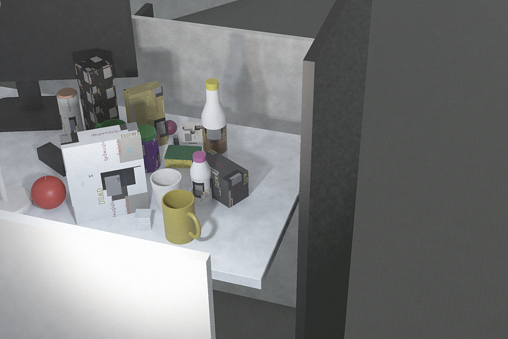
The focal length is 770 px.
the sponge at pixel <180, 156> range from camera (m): 1.91
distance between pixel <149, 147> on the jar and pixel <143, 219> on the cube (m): 0.22
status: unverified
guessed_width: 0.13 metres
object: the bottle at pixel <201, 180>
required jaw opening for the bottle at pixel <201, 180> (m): 0.05
